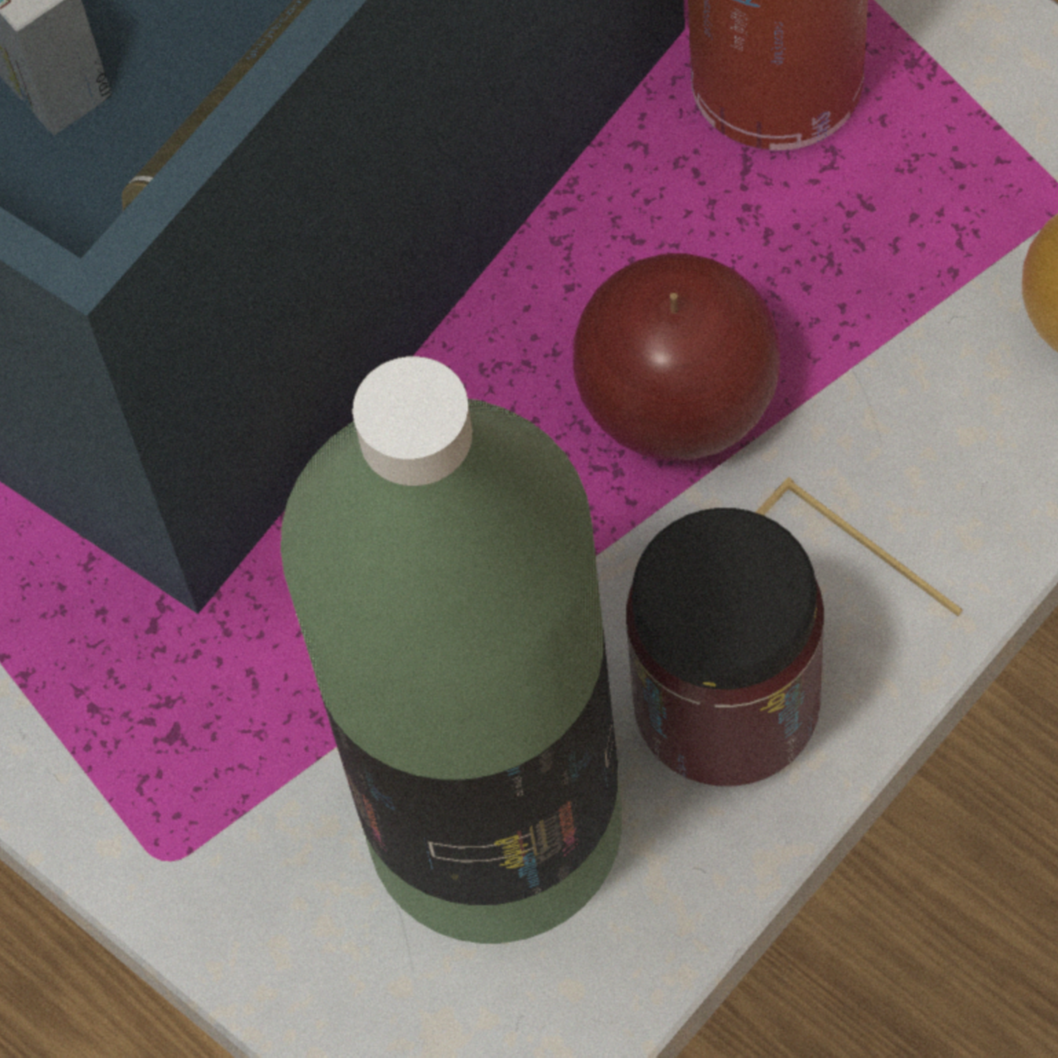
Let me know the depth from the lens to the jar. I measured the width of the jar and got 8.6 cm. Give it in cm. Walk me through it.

Physical span = 8.6 cm (as stated)
Edges: (629, 647), (822, 647)
Span in pixels = 822 - 629 = 193 px
Focal length: about 3360 px
Depth = focal length * physical span / span in pixels = 3360 * 8.6 / 193 = 149.7 cm
